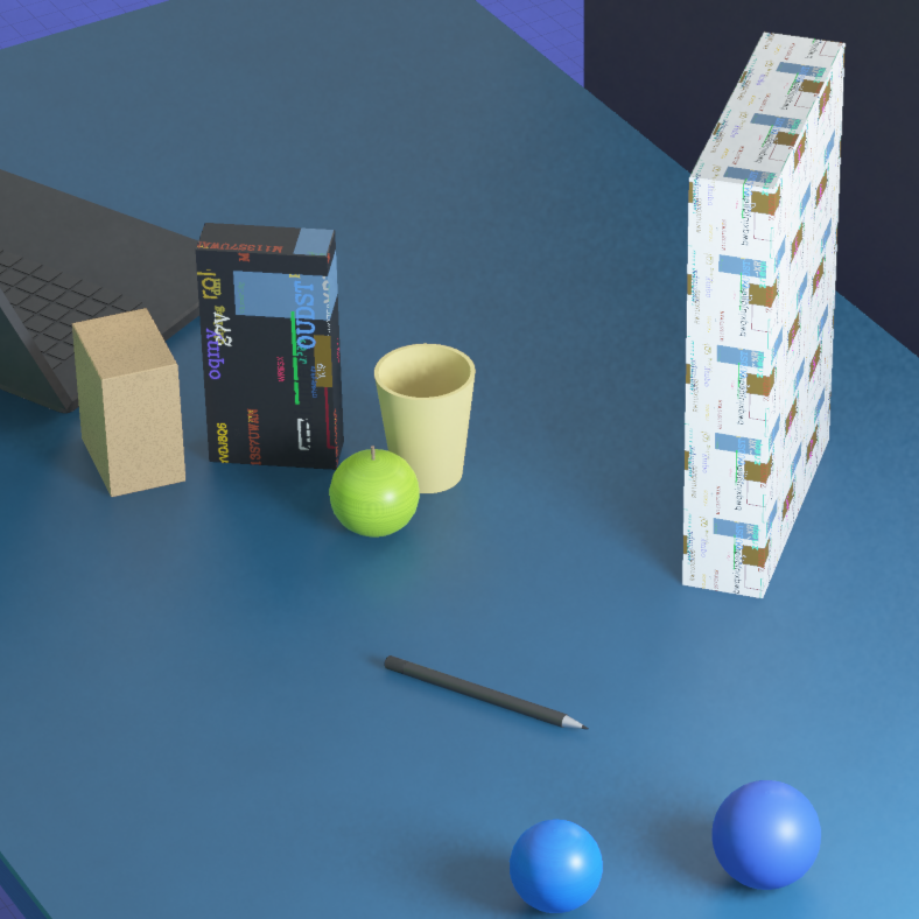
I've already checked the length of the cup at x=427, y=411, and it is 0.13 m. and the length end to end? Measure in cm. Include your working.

True size = 13.0 cm (given)
There's nothing to calculate: the length is 13.0 cm.
